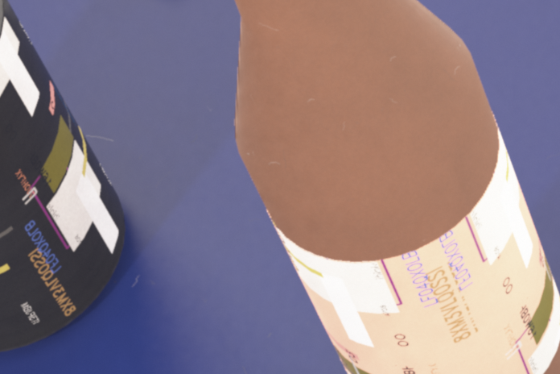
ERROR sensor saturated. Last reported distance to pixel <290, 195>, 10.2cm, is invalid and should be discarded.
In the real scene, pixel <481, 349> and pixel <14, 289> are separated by 16.8cm, point to point.
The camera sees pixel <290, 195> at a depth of 60.7cm.
